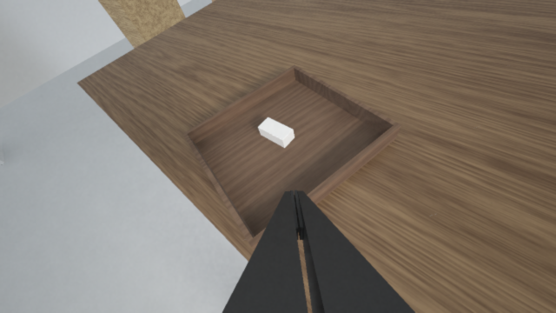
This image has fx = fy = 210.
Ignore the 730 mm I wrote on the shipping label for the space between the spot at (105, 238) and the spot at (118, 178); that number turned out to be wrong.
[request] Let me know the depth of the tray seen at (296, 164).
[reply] ~360 mm
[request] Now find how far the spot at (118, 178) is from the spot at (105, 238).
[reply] ~503 mm
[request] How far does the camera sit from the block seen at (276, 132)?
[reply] ~379 mm
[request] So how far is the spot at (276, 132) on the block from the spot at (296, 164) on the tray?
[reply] ~70 mm
